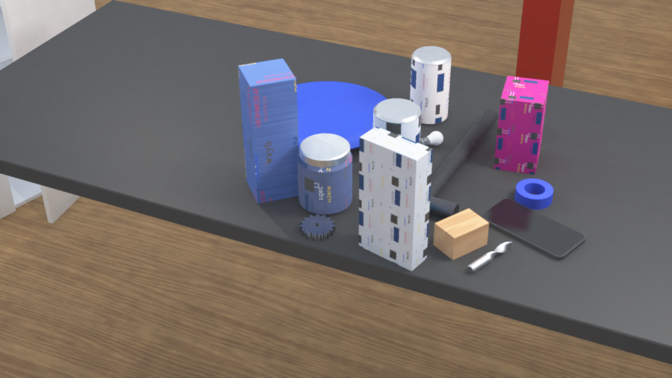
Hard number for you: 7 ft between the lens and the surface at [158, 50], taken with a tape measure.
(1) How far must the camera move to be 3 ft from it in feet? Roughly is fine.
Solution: That would be 4 ft.
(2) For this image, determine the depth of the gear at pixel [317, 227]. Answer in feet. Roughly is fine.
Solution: That's 5 ft.
